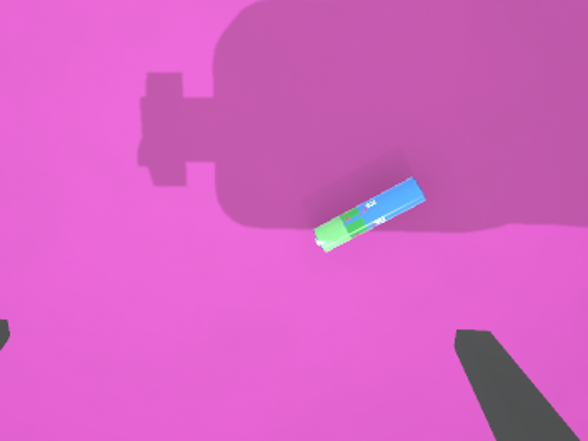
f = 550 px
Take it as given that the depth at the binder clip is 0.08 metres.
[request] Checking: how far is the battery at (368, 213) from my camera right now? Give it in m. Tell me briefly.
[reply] The battery at (368, 213) sits about 0.216 metres away.
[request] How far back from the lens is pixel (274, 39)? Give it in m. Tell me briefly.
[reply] That's 0.203 metres.
